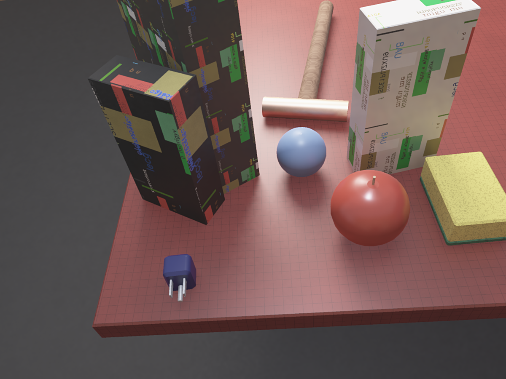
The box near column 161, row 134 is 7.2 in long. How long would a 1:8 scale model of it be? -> 0.9 in
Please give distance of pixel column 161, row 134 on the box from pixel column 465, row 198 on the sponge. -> 11.6 in
